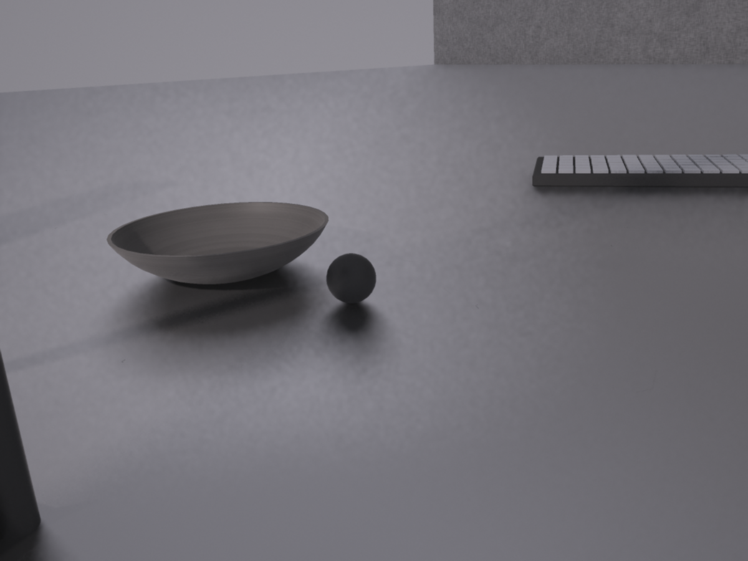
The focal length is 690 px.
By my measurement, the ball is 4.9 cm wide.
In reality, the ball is 4.9 cm wide.
